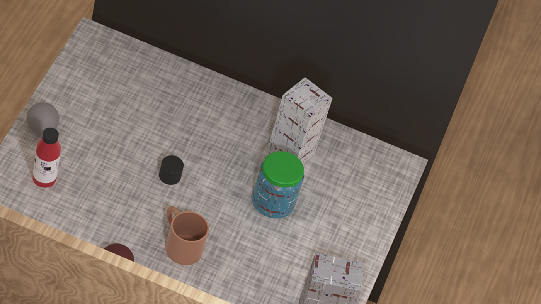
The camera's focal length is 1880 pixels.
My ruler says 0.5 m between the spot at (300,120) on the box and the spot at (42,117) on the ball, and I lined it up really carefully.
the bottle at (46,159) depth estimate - 3.54 m.
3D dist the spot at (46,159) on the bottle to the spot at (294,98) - 0.49 m.
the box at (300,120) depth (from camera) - 3.64 m.
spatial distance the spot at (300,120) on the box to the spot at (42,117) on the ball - 0.5 m.
